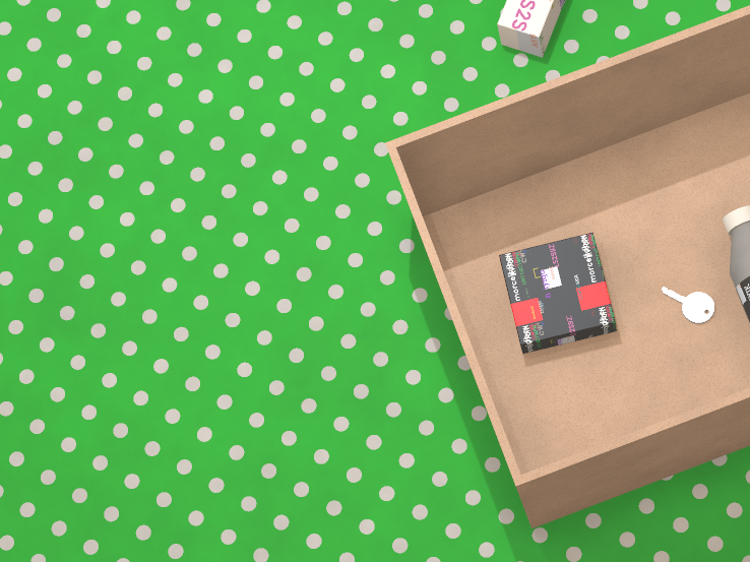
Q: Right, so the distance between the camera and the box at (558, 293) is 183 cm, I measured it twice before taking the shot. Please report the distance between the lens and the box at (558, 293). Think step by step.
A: Distance ≈ 183.0 cm (your figure)
No estimate is needed, so the answer is 183.0 cm.
